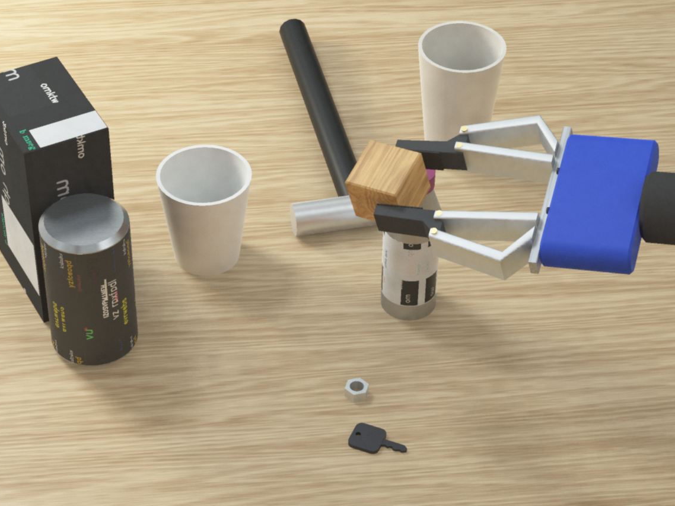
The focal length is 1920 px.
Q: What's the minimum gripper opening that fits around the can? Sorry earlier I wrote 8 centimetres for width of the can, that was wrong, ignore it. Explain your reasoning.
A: Depth: about 141.4 cm
Endpoints: (45, 284), (133, 274)
Size in pixels = sqrt((133 - 45)^2 + (284 - 274)^2) = 89 px
Real size = depth * size in pixels / focal length = 141.4 * 89 / 1920 = 6.6 cm
